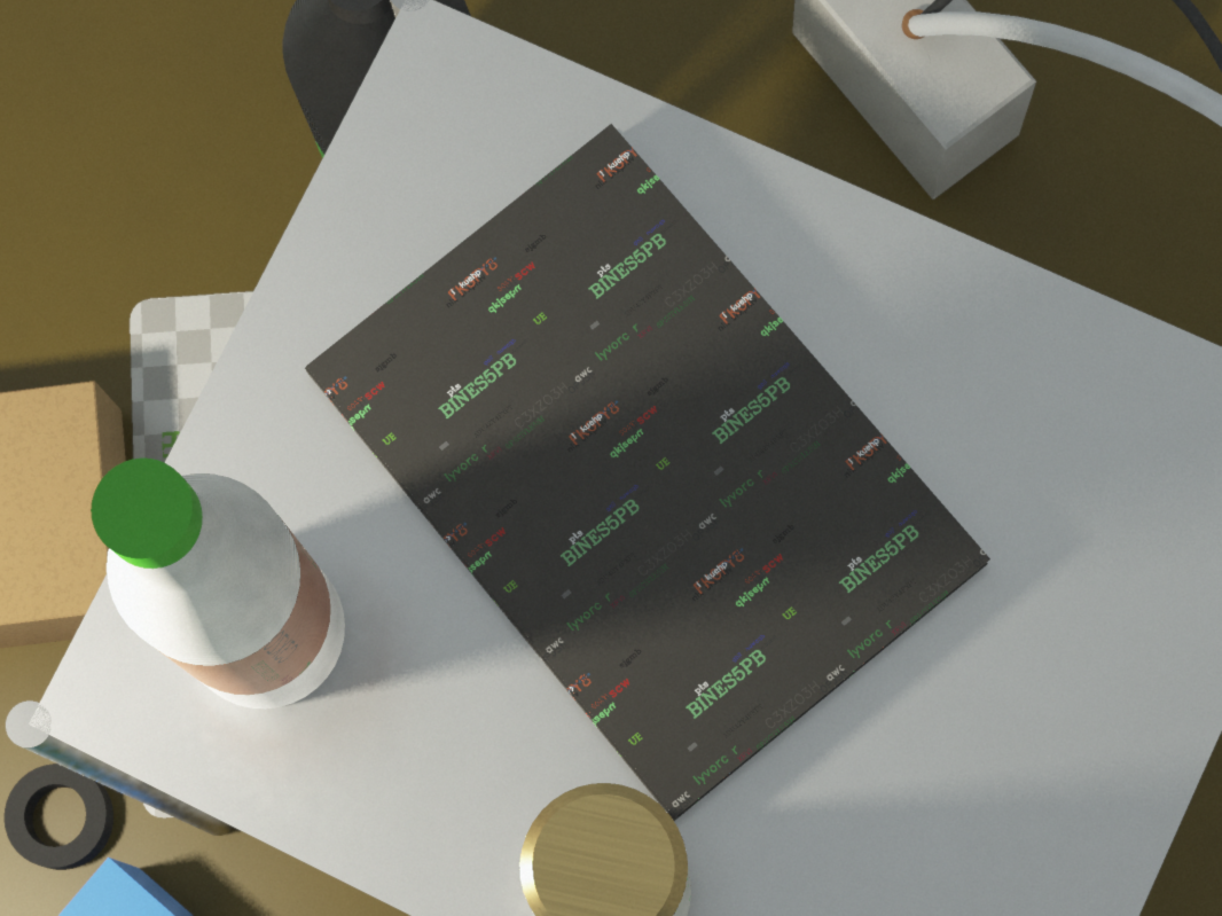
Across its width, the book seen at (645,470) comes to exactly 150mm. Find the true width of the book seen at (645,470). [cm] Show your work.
Real span = 15.0 cm (your figure)
There's nothing to calculate: the width is 15.0 cm.
